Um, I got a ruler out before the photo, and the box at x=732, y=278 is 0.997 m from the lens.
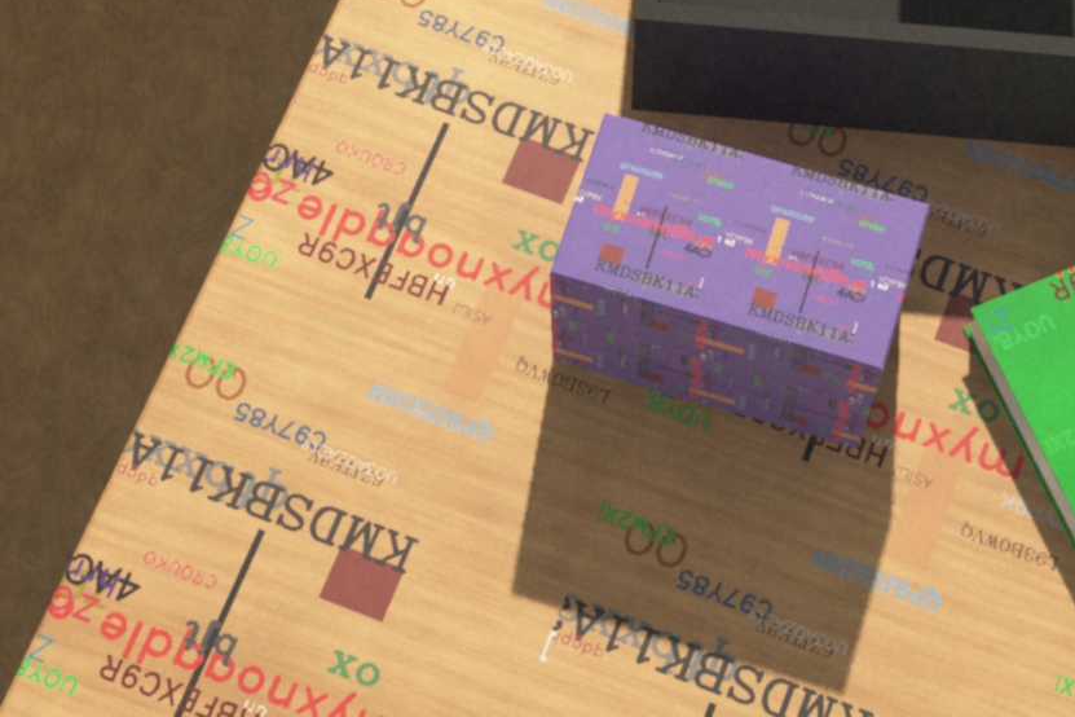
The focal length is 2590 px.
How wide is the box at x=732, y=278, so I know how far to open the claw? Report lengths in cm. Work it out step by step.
Depth: about 99.7 cm (as stated)
Opposite edges: (565, 230), (894, 327)
Apparent span = sqrt((894 - 565)^2 + (327 - 230)^2) = 343 px
Real span = depth * apparent span / focal length = 99.7 * 343 / 2590 = 13.2 cm
